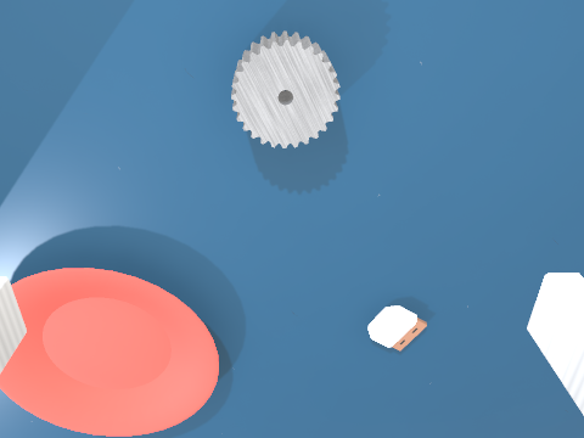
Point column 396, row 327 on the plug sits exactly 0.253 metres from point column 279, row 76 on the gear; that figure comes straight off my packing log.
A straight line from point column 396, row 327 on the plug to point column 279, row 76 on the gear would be 0.253 metres long.
